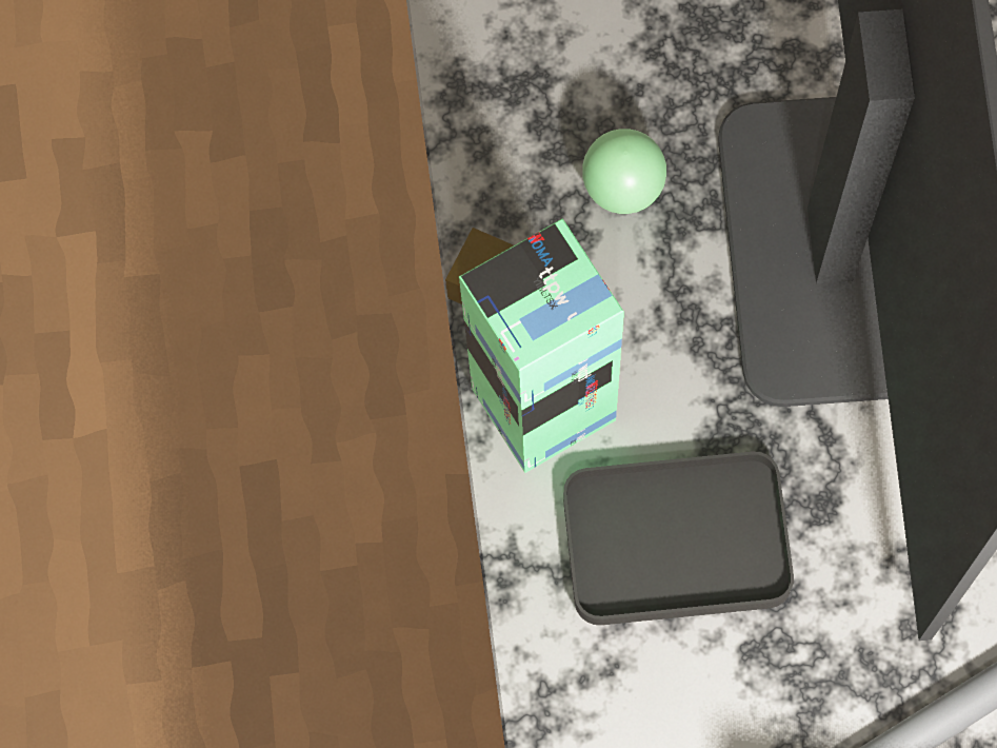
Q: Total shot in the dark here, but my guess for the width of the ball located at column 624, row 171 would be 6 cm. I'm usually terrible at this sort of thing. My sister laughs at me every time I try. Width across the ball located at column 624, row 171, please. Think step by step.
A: Depth ≈ 147.4 cm
Opposite edges: (582, 171), (665, 171)
Apparent span = 665 − 582 = 83 px
Focal length ≈ 2210 px
Actual span = depth × apparent span / focal length = 147.4 × 83 / 2210 = 5.5 cm
